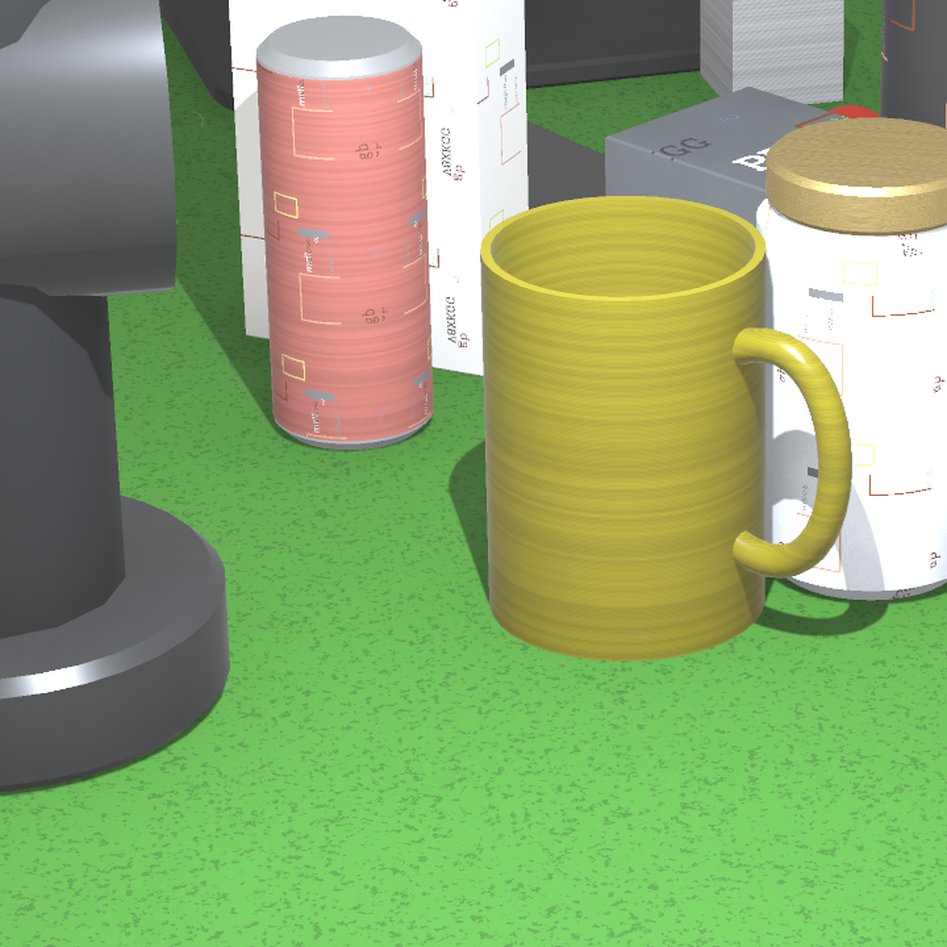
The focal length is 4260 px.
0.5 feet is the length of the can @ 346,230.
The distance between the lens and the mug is 4.4 feet.
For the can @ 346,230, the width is 0.2 feet.
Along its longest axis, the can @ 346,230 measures 0.5 feet.
